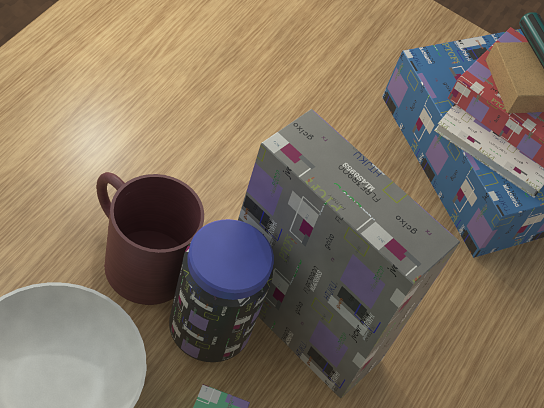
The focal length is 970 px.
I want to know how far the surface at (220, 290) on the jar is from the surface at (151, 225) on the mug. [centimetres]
18.3 cm
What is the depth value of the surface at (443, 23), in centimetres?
119.6 cm
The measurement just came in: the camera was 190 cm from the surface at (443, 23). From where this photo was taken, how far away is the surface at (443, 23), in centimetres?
190 cm
